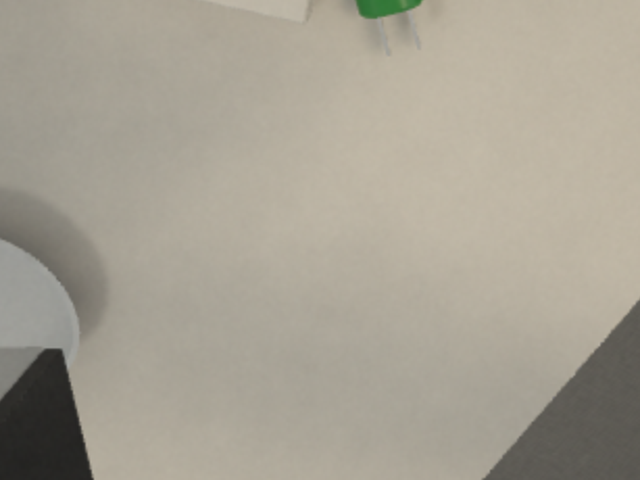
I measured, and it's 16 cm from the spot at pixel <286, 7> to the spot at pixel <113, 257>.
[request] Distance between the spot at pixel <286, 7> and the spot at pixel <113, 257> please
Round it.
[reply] 16 cm
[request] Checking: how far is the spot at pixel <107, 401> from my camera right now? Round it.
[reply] 43 cm
